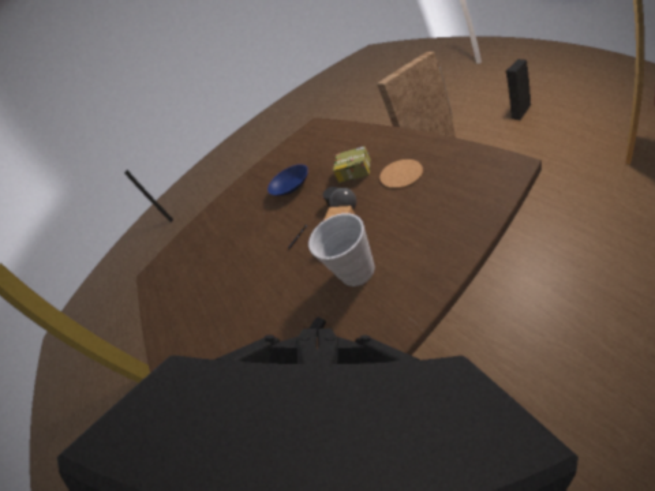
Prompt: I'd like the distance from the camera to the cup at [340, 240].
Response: approximately 49.8 cm

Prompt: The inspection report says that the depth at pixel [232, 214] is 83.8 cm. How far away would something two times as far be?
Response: 167.6 cm

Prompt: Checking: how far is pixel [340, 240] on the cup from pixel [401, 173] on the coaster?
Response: approximately 24 cm

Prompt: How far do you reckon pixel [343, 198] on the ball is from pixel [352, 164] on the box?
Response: approximately 13 cm

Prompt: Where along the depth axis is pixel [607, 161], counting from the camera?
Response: approximately 116.5 cm

